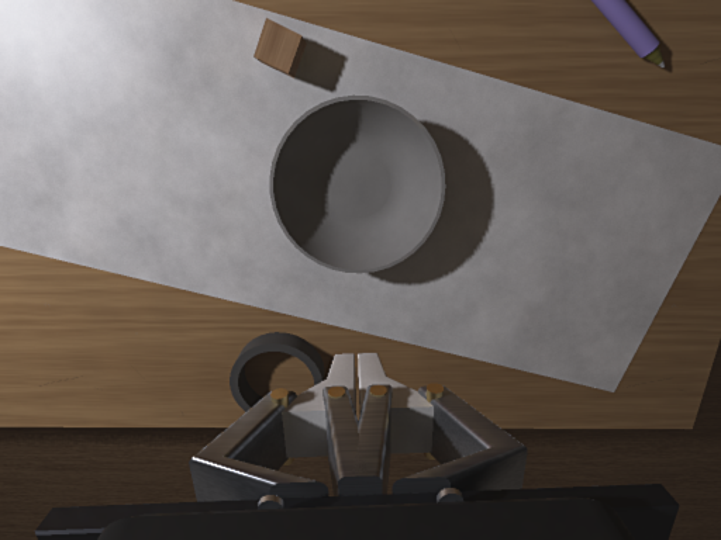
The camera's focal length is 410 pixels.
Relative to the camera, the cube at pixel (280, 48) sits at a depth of 12.1 inches.
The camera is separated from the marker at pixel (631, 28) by 12.4 inches.
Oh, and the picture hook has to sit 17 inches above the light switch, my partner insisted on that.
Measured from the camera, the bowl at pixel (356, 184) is 14.3 inches away.
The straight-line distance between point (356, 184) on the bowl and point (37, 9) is 11.4 inches.
